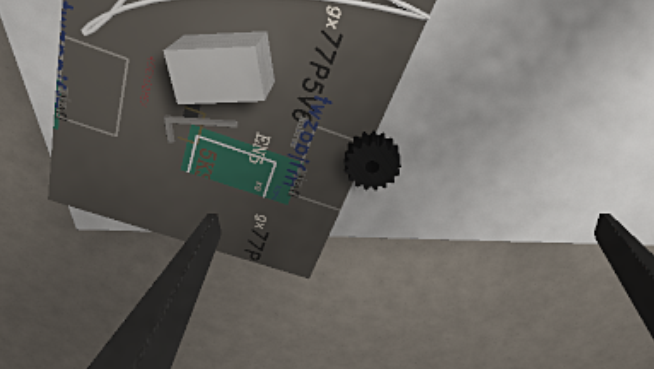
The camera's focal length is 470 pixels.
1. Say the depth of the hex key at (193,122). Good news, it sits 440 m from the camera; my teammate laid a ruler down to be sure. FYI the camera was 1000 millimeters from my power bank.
It looks closer to 444 millimeters, so I'd double-check that 440 m.
